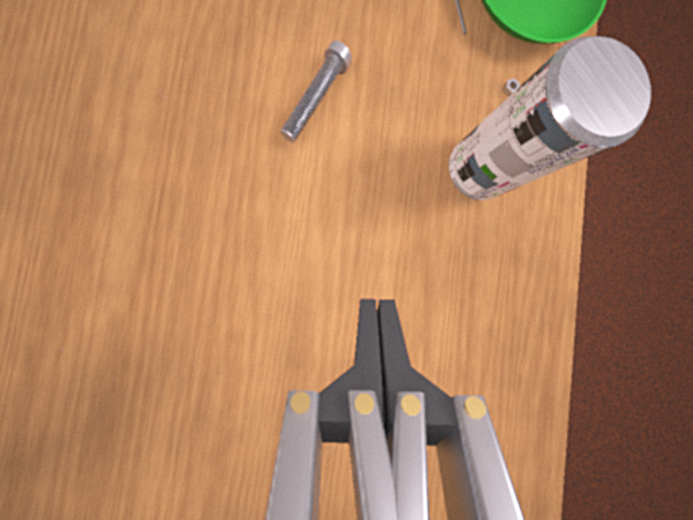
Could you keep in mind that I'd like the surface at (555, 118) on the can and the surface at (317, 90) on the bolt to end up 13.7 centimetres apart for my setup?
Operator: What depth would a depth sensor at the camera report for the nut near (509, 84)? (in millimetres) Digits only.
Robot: 279
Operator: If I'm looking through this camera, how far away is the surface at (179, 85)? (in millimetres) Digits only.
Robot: 246
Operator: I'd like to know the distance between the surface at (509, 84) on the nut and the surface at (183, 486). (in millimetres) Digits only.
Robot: 490
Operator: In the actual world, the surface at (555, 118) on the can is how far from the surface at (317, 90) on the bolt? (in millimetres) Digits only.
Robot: 184
